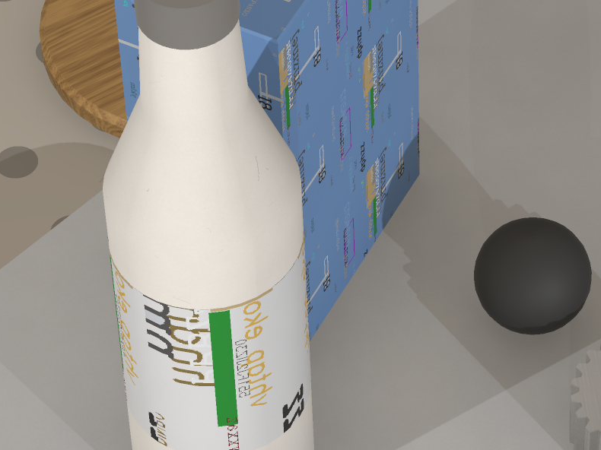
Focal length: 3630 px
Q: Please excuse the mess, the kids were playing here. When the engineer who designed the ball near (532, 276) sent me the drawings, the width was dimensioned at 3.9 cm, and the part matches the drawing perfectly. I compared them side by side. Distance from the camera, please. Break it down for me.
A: Real size = 3.9 cm (your figure)
Endpoints: (491, 317), (574, 234)
Size in pixels = √((574 - 491)² + (317 - 234)²) = 117 px
Depth = focal length × real size / size in pixels = 3630 × 3.9 / 117 = 121.0 cm
